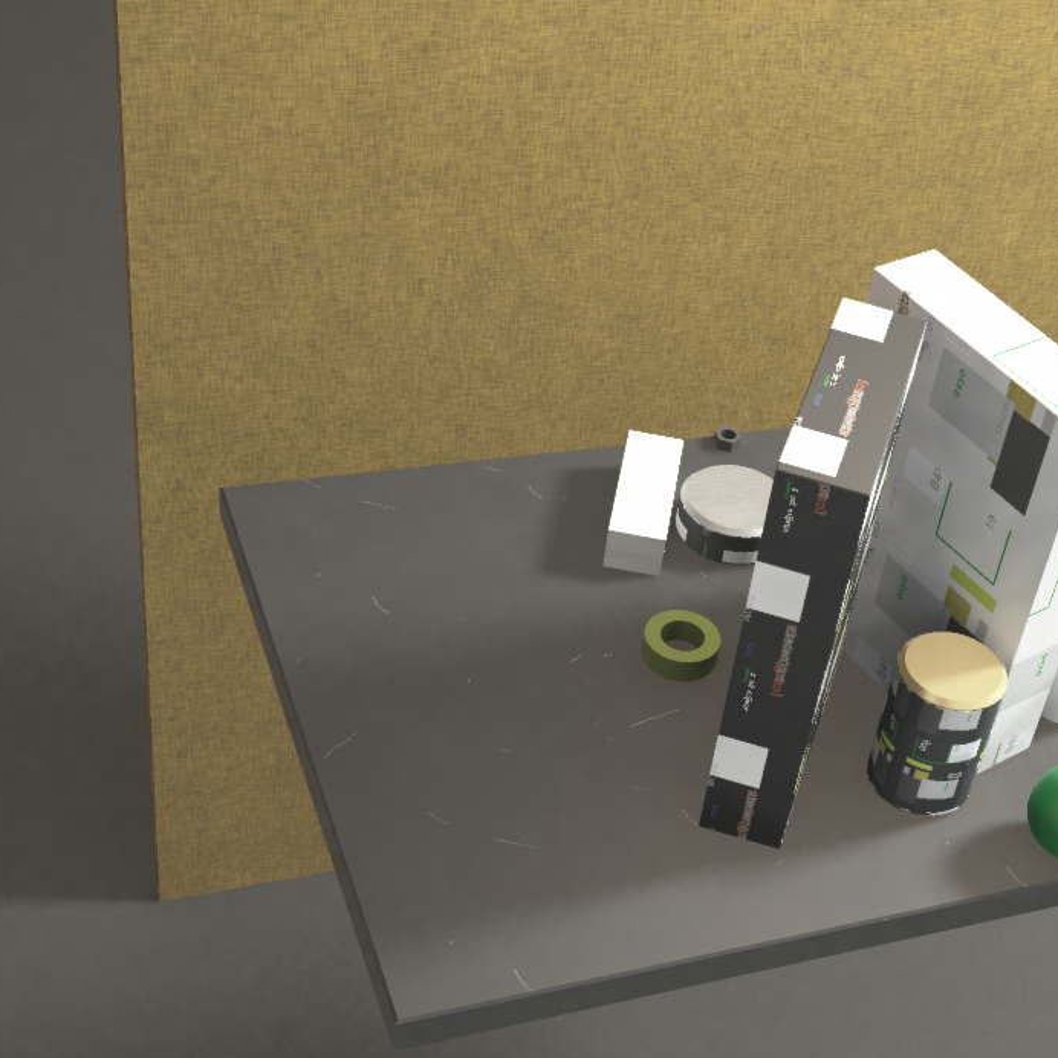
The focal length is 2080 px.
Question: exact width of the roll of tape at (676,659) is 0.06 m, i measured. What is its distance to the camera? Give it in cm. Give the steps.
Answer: Physical size = 6.0 cm (given)
Edge pixels: (644, 638), (718, 653)
Apparent size = √((718 − 644)² + (653 − 638)²) = 76 px
Distance = focal length × physical size / apparent size = 2080 × 6.0 / 76 = 164.2 cm
